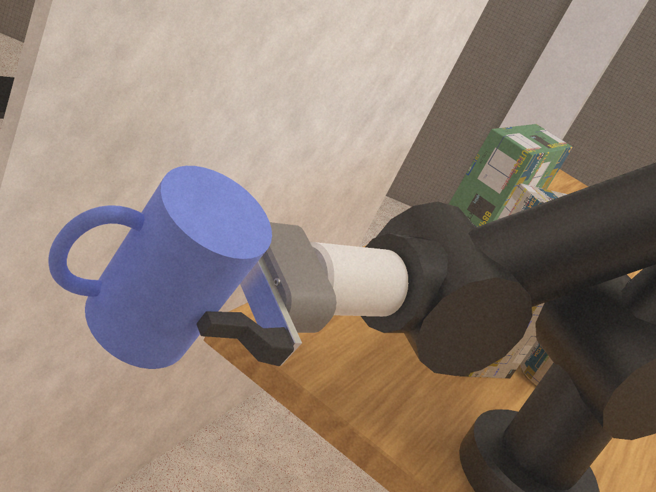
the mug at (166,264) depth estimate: 43.9 cm
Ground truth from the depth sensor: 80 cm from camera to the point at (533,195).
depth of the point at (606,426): 63.3 cm
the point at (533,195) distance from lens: 80 cm
